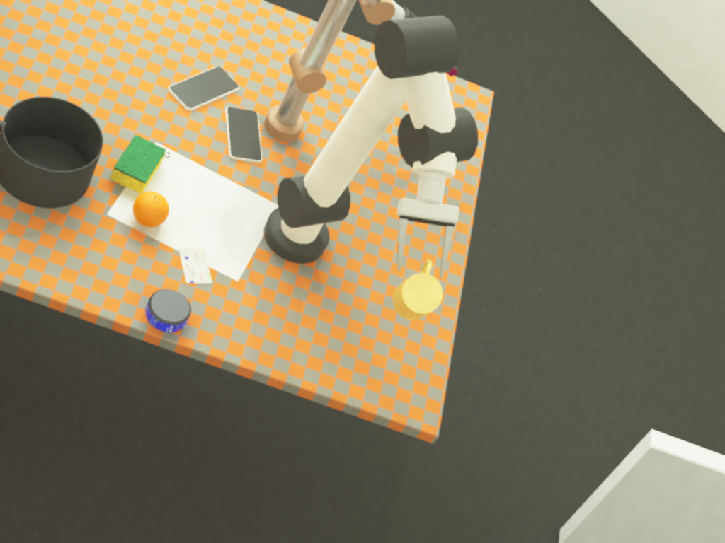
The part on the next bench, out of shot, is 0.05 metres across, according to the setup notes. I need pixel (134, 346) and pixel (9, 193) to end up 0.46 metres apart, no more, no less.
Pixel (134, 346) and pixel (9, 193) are 1.02 metres apart.
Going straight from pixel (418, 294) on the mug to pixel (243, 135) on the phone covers 0.76 metres.
